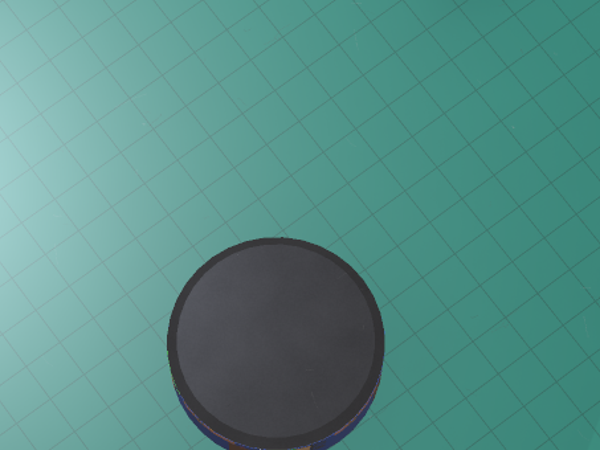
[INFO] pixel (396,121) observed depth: 107.8 cm.
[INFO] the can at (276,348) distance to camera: 101.7 cm.
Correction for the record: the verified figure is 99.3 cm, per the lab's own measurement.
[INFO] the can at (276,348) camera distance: 99.3 cm.
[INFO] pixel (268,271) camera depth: 100.1 cm.
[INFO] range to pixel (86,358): 102.7 cm.
